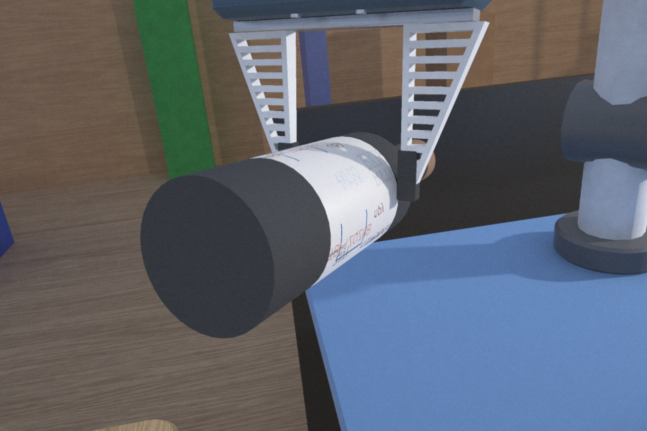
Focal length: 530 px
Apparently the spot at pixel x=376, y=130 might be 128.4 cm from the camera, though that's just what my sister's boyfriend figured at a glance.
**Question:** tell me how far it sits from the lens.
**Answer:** Somewhere near 92.3 cm.

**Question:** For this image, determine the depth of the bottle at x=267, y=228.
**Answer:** 17.4 cm.

